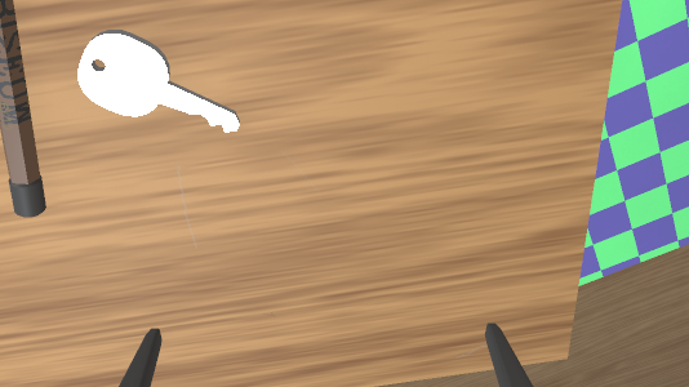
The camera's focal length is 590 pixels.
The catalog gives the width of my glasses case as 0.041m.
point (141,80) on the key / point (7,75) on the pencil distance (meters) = 0.037
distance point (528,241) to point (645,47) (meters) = 0.081
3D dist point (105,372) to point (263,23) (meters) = 0.168
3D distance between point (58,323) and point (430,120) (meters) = 0.165
